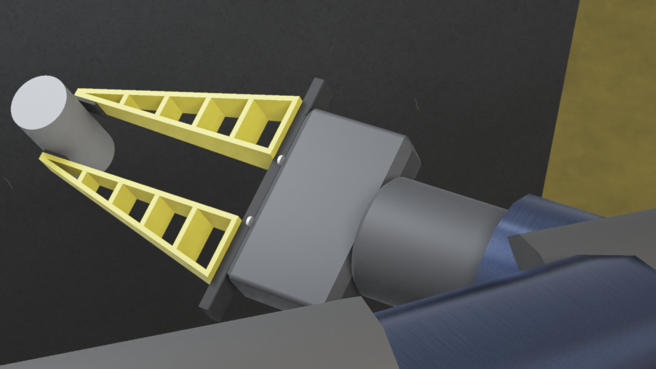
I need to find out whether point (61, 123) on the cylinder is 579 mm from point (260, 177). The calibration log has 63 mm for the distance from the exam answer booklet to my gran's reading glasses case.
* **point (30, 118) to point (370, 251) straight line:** 198 mm.
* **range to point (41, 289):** 1335 mm.
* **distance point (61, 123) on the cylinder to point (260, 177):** 522 mm.
